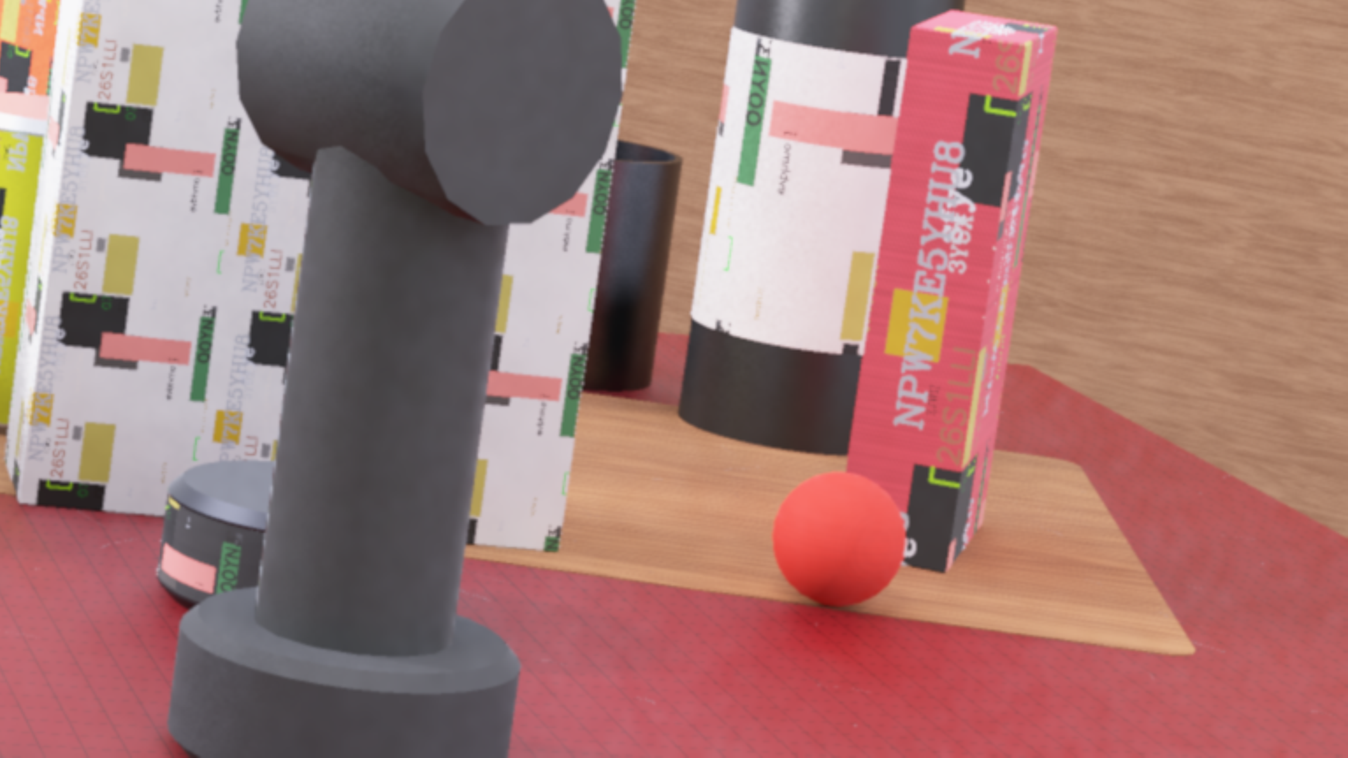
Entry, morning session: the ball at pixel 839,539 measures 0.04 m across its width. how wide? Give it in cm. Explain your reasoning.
Actual size ≈ 4.0 cm (given)
Answer: 4.0 cm
